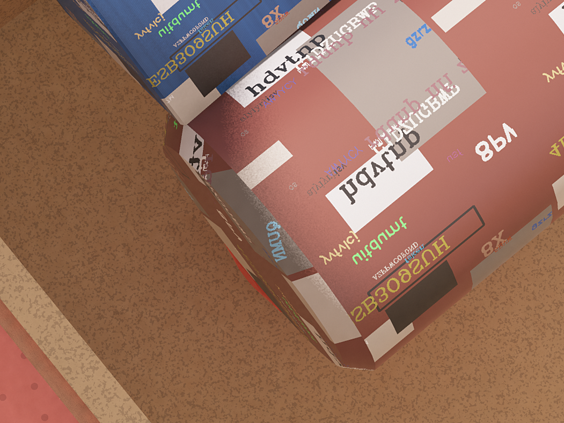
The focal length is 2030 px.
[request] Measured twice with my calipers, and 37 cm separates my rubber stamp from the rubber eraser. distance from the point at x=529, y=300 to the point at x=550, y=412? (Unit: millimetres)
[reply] Around 38 millimetres.
